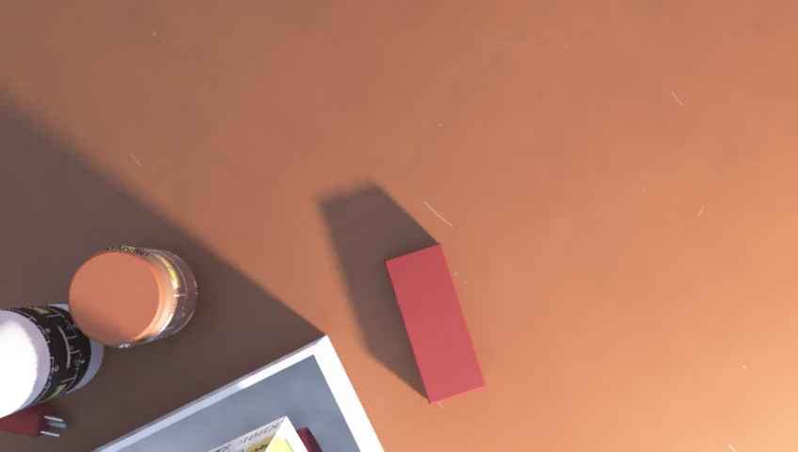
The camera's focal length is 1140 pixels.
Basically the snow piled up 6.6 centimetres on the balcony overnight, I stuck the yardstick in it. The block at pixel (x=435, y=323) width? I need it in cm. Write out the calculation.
Depth ≈ 94.2 cm
Edge pixels: (407, 332), (462, 314)
Size in pixels = √((462 - 407)² + (332 - 314)²) = 58 px
True size = depth × size in pixels / focal length = 94.2 × 58 / 1140 = 4.8 cm
